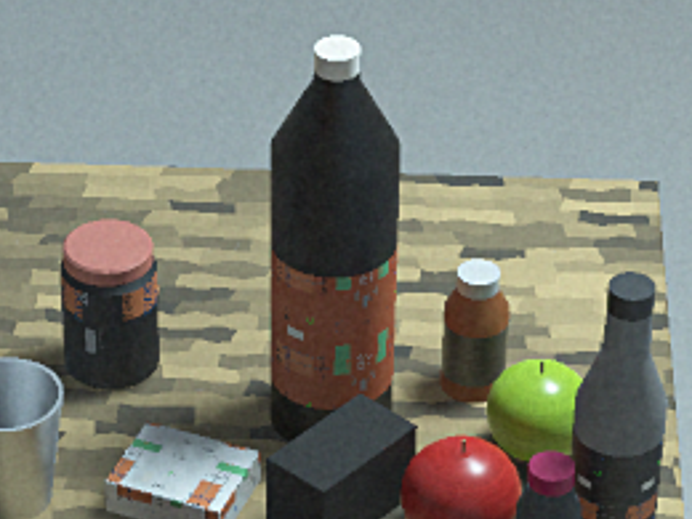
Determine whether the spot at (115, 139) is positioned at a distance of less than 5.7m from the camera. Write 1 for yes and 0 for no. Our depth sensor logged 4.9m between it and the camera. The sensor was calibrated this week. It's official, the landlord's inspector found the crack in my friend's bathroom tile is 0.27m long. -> 1
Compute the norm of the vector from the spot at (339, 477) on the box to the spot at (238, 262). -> 0.42m
